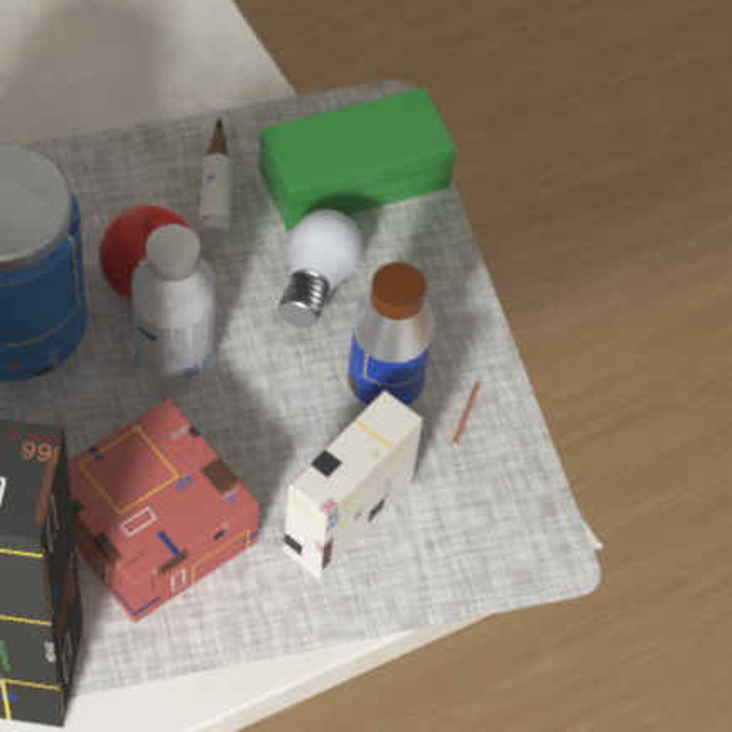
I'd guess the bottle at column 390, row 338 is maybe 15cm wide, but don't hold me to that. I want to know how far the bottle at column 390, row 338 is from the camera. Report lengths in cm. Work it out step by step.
Physical size ~ 4.2 cm
Edge pixels: (353, 335), (429, 343)
Apparent size = sqrt((429 - 353)**2 + (343 - 335)**2) = 76 px
Focal length ~ 2060 px
Distance from the camera = focal length * physical size / apparent size = 2060 * 4.2 / 76 = 113.8 cm
